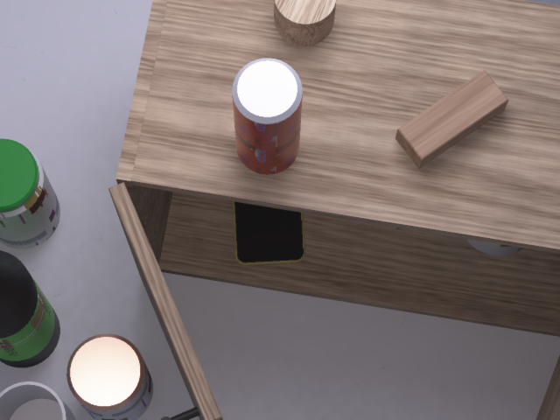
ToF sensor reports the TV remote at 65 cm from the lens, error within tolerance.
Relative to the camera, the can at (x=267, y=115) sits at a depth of 108.8 cm.
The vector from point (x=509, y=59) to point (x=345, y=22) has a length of 14.5 cm.
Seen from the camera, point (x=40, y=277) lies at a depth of 151.3 cm.
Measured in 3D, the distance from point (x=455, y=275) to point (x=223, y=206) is 25.1 cm.
